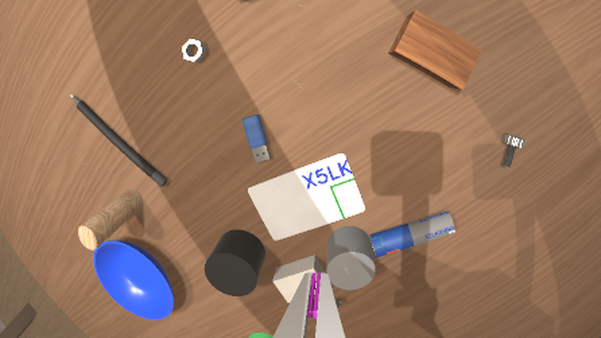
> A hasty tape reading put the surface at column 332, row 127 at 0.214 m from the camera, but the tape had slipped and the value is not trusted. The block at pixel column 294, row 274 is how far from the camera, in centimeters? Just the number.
24.6
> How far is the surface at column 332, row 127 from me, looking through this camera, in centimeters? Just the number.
22.3
